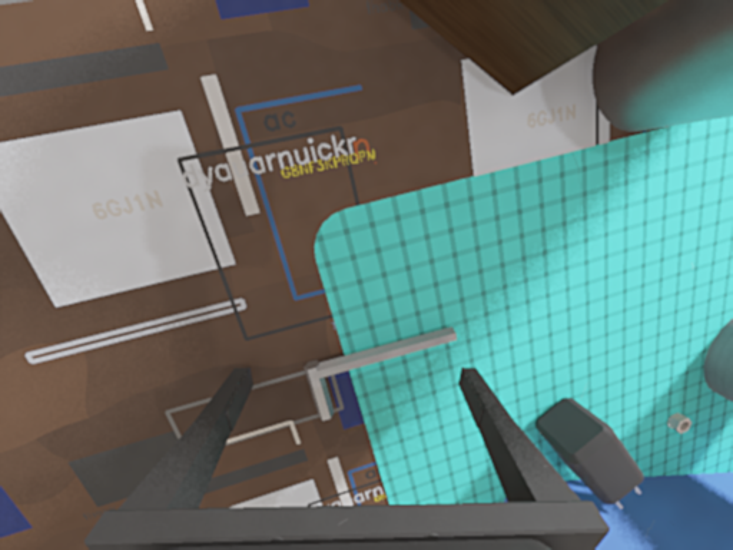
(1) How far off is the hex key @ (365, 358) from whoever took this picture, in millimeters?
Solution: 116
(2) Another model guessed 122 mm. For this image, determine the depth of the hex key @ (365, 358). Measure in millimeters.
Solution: 116
